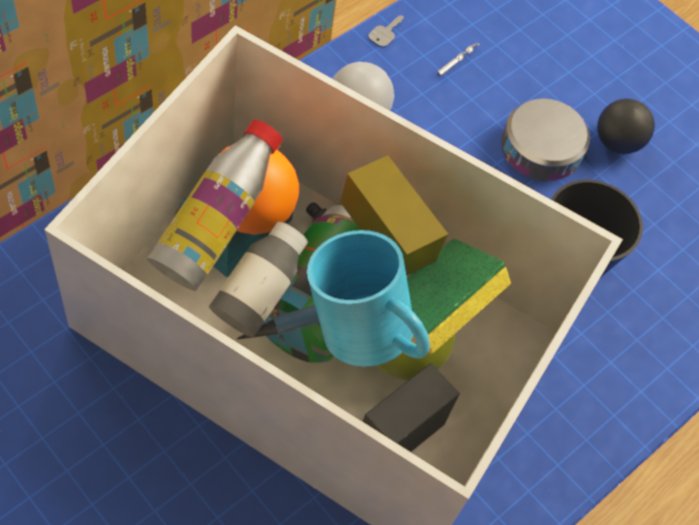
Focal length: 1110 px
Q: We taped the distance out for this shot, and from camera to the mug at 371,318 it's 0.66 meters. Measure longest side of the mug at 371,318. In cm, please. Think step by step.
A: Distance from the camera = 66.0 cm (from the question)
Edge pixels: (347, 233), (383, 363)
Size in pixels = sqrt((383 - 347)^2 + (363 - 233)^2) = 135 px
Real size = distance from the camera * size in pixels / focal length = 66.0 * 135 / 1110 = 8.0 cm
